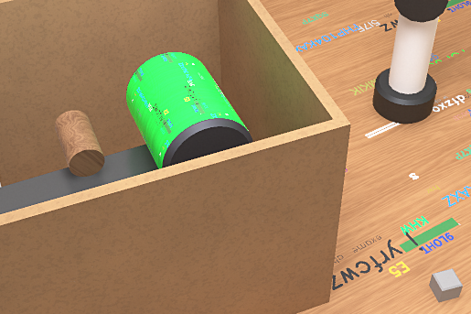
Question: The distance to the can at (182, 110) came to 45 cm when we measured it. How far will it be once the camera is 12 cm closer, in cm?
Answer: 33 cm.

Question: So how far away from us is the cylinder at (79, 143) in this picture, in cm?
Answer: 47.3 cm.

